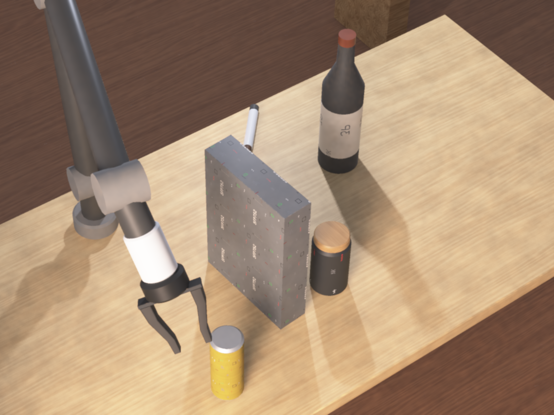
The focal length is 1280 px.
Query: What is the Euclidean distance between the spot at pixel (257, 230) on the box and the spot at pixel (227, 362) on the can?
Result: Approx. 0.22 m.
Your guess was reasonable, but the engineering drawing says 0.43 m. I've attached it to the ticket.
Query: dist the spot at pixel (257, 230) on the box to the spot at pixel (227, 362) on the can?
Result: 0.43 m.
